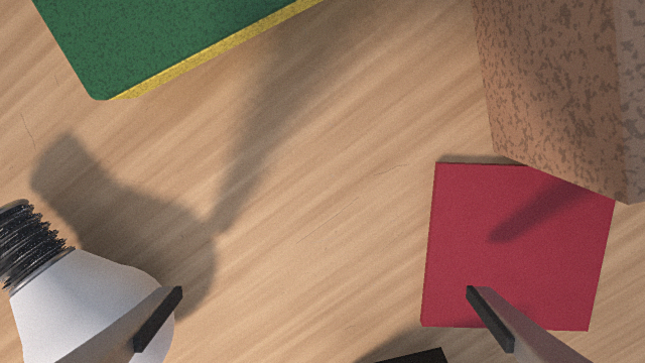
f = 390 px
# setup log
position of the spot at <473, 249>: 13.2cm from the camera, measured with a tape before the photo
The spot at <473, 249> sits 13.2cm from the camera.
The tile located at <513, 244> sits 13.1cm from the camera.
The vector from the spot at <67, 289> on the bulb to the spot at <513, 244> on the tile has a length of 13.6cm.
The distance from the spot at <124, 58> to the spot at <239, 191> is 5.2cm.
